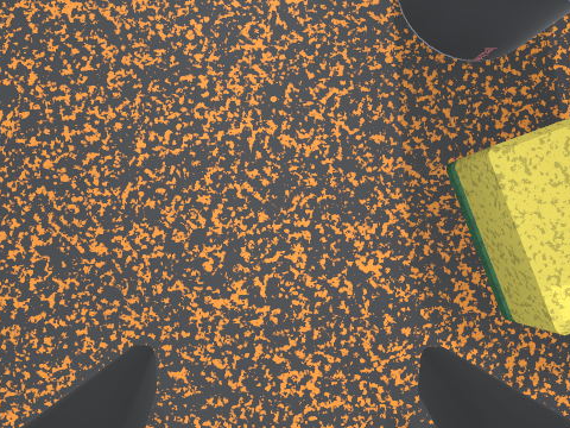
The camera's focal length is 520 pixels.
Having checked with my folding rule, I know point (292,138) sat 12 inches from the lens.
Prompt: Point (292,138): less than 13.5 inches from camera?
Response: yes

